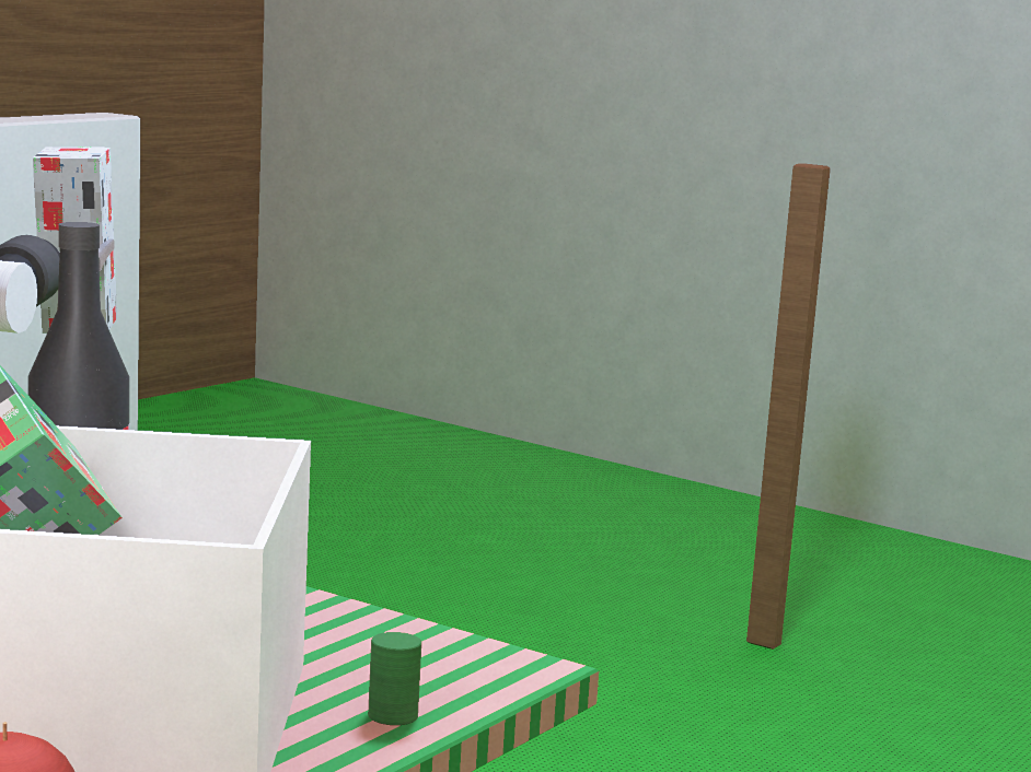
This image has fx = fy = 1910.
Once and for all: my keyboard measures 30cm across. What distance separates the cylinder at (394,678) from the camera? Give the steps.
Actual size ~ 6.2 cm
Edge pixels: (392, 724), (396, 633)
Size in the image = sqrt((396 - 392)**2 + (724 - 633)**2) = 91 px
Distance = focal length * actual size / size in the image = 1910 * 6.2 / 91 = 130.1 cm
